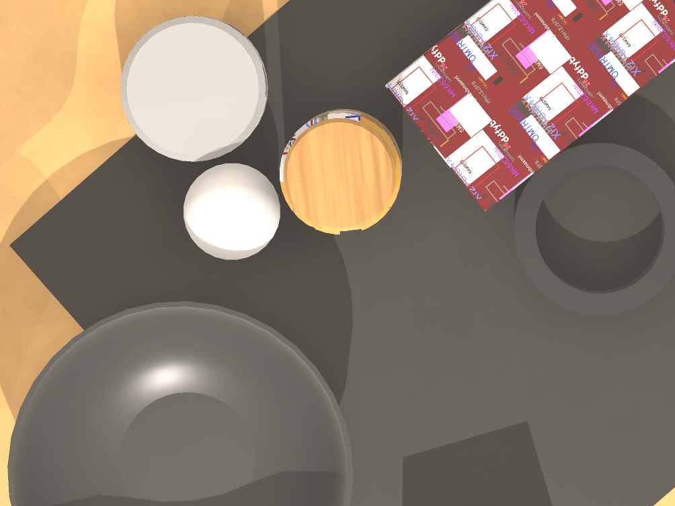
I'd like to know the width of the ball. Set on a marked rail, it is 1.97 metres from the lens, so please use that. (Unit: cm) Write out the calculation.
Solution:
Depth: about 197.0 cm, as given
Edges: (183, 211), (280, 211)
Size in the image = 280 - 183 = 97 px
Focal length: about 3850 px
Actual size = depth * size in the image / focal length = 197.0 * 97 / 3850 = 5.0 cm
